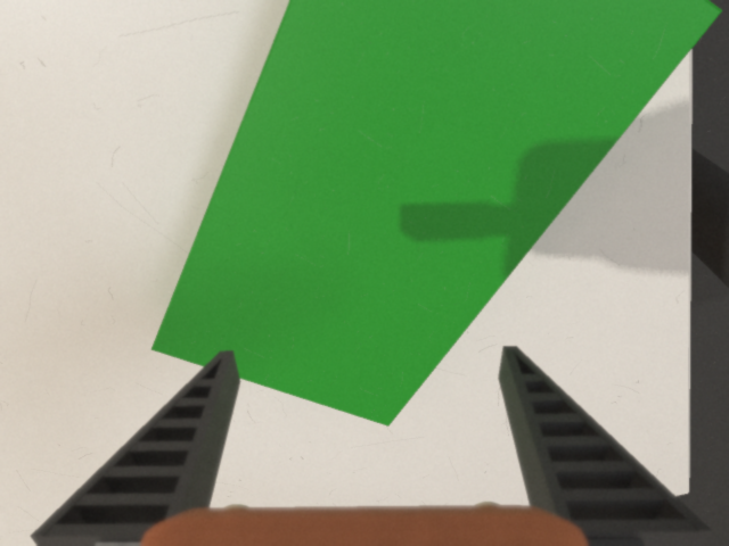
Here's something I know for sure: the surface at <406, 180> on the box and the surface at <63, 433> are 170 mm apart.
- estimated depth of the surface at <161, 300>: 173 mm
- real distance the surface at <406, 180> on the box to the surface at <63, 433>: 170 mm
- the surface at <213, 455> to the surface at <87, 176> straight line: 104 mm
